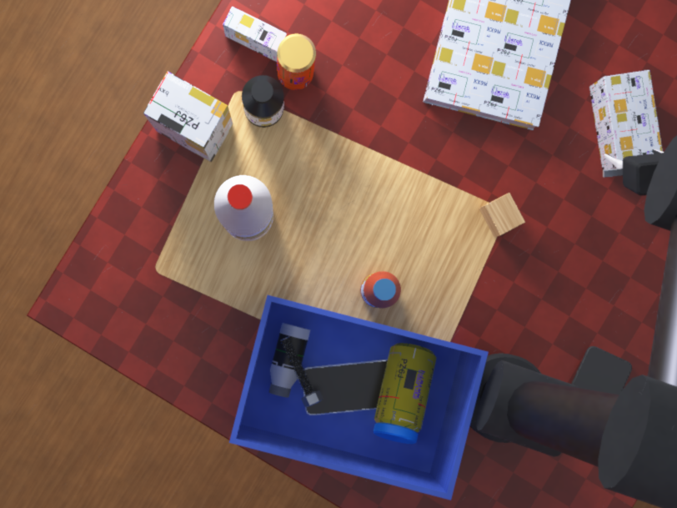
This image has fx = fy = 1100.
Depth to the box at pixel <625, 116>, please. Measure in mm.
1580 mm
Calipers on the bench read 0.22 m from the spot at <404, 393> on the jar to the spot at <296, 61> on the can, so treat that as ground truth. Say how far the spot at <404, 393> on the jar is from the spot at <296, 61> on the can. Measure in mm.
220 mm
